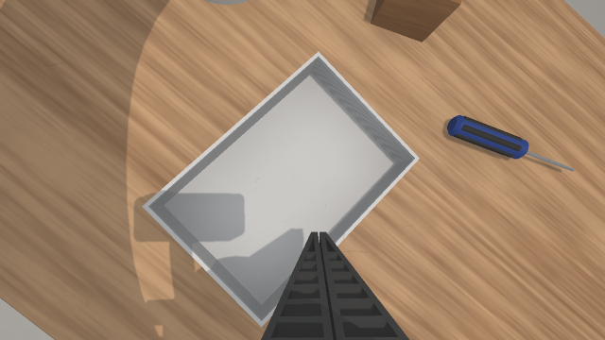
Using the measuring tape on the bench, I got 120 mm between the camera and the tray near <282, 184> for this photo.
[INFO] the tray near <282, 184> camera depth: 120 mm
